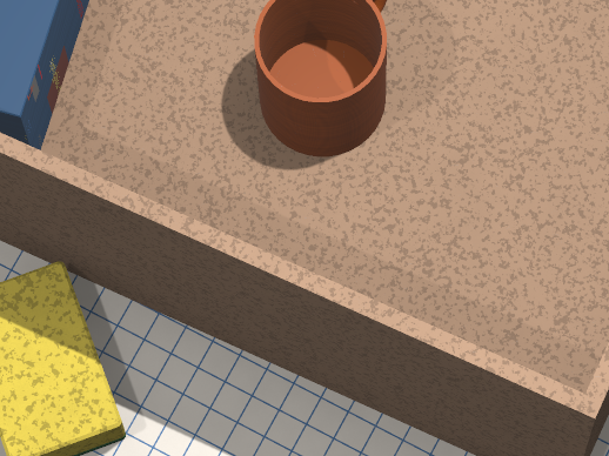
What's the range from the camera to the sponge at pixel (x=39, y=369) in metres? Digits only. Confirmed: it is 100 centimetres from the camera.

1

